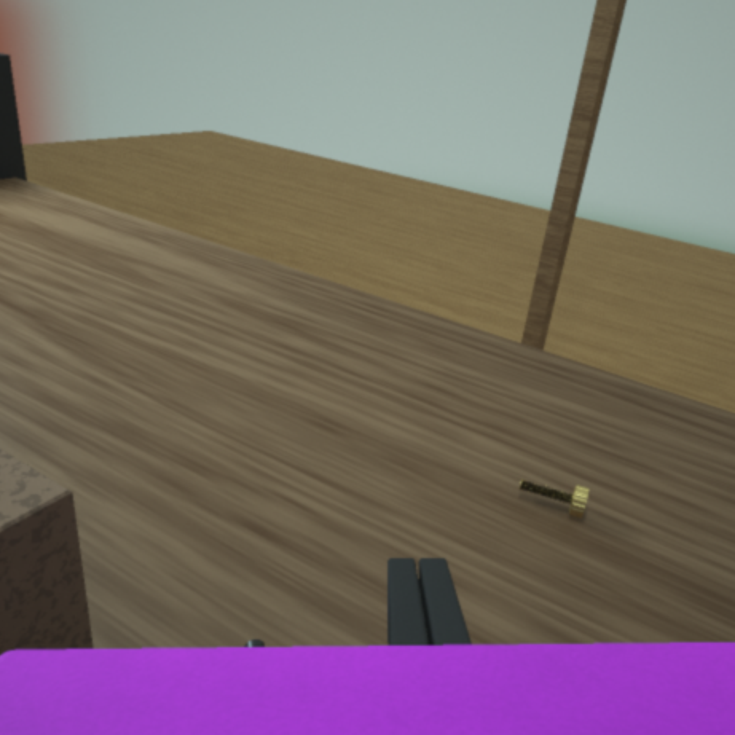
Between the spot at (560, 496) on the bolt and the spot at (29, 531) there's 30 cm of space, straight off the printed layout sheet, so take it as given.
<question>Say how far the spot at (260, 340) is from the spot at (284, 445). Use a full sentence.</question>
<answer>From the spot at (260, 340) to the spot at (284, 445) it is 16.8 cm.</answer>
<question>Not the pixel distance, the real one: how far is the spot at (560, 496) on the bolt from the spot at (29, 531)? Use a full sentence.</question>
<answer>Taking depth into account, the spot at (560, 496) on the bolt and the spot at (29, 531) are 30 cm apart.</answer>
